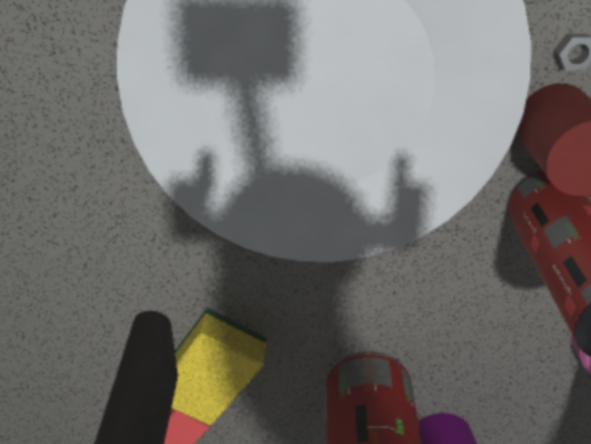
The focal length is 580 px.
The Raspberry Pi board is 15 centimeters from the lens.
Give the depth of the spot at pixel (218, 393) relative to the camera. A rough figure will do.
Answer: 48 centimeters
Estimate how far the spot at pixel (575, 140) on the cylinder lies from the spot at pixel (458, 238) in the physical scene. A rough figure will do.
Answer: 13 centimeters
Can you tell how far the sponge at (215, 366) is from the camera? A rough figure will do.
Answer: 46 centimeters
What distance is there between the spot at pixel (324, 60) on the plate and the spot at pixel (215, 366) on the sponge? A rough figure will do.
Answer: 25 centimeters
